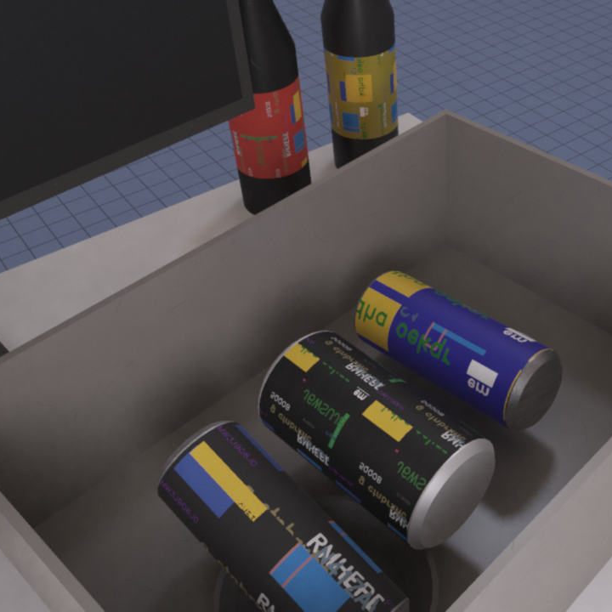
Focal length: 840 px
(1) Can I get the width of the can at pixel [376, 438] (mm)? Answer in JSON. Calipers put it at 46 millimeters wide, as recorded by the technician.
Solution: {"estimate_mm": 46}
